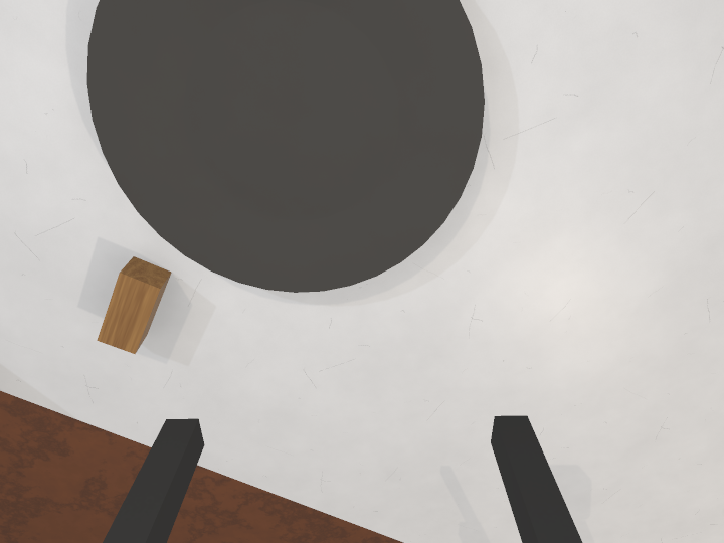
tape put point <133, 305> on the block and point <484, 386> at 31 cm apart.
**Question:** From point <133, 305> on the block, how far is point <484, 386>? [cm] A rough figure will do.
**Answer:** 31 cm

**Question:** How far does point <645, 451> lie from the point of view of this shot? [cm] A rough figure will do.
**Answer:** ~48 cm

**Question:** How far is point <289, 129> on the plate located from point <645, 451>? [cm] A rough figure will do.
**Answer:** ~48 cm

